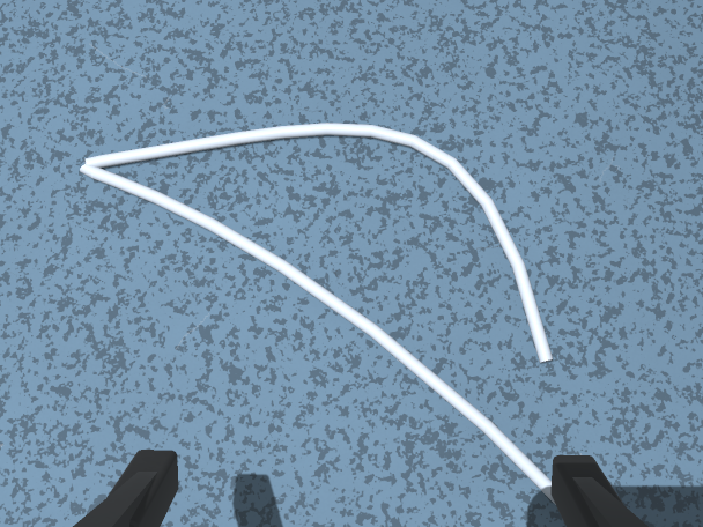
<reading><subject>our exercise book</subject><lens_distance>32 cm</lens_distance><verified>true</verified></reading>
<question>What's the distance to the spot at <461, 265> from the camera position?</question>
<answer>25.1 cm</answer>
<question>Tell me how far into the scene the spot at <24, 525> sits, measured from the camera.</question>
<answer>23.3 cm</answer>
